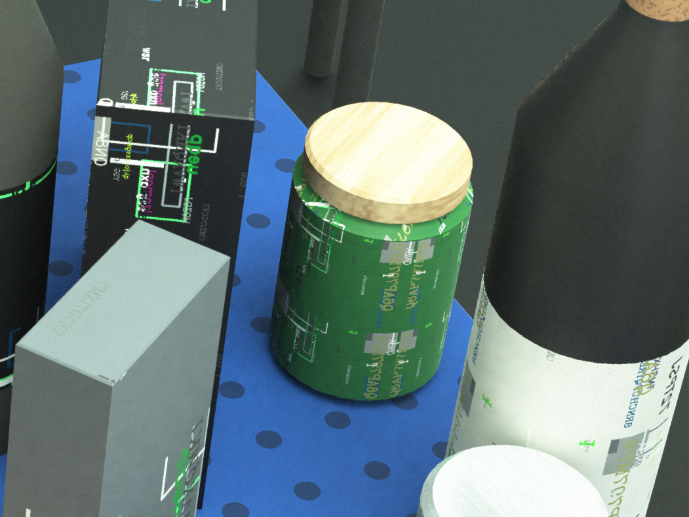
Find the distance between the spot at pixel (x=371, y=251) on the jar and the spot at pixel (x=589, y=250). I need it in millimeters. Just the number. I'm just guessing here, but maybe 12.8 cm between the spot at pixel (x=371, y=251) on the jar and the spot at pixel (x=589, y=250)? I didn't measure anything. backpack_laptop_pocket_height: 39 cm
189
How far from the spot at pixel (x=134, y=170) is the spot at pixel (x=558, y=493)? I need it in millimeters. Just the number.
209
